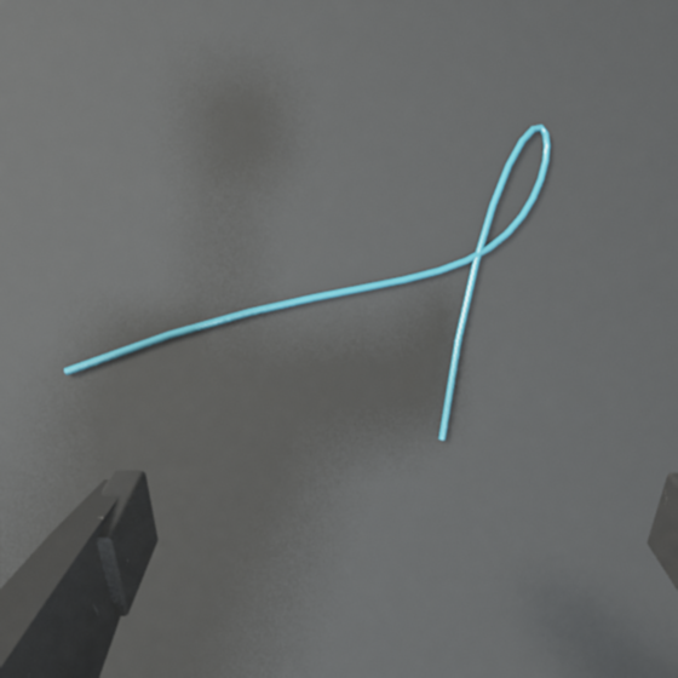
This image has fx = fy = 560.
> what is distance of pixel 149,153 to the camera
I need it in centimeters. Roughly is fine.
I'd estimate 24 centimeters.
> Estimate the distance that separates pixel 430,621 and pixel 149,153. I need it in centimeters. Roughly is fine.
That's roughly 24 centimeters.
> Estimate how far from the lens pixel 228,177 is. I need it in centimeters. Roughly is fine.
About 24 centimeters.
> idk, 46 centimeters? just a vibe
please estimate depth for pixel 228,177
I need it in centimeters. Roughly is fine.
That's 24 centimeters.
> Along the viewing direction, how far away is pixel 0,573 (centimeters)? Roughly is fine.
About 22 centimeters.
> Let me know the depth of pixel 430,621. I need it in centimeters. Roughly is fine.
The camera is 26 centimeters from pixel 430,621.
